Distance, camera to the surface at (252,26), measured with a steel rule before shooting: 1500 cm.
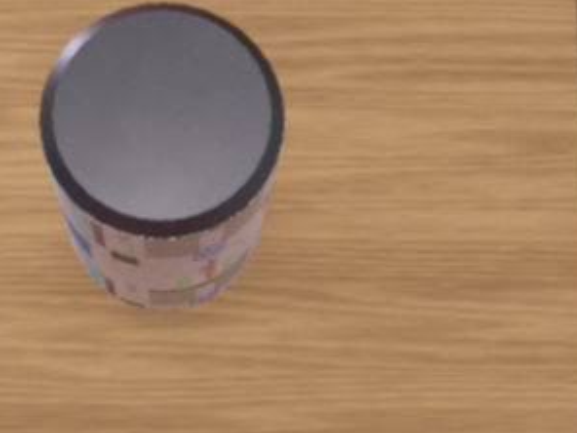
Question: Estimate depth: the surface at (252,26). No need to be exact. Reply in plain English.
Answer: I think there's been a mix-up: it looks like 52 cm, not 1500 cm.

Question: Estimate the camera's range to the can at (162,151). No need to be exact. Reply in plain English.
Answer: Its depth is about 38 cm.

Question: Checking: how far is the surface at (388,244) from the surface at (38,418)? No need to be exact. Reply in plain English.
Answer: Looks like 13 cm.

